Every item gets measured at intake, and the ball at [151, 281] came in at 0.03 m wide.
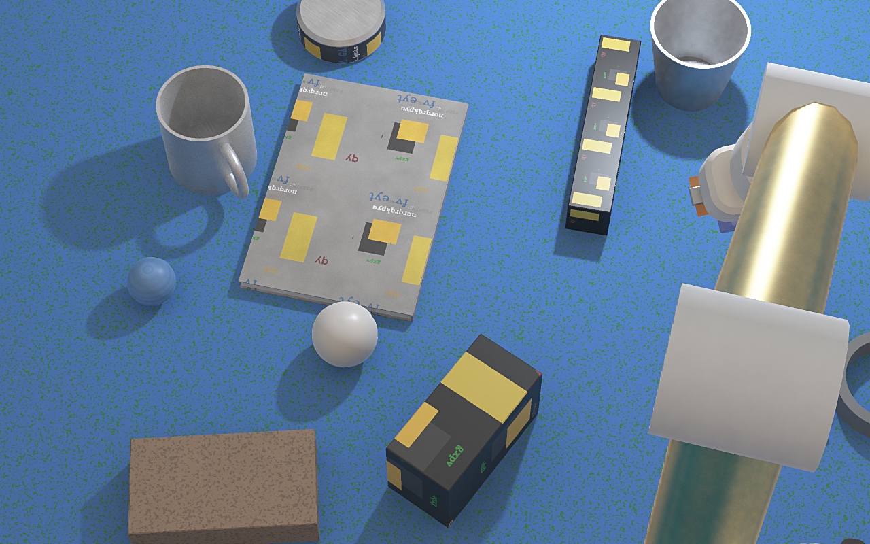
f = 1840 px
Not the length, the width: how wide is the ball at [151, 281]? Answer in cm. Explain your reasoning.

Actual size: about 3.0 cm (as stated)
There's nothing to calculate: the width is 3.0 cm.
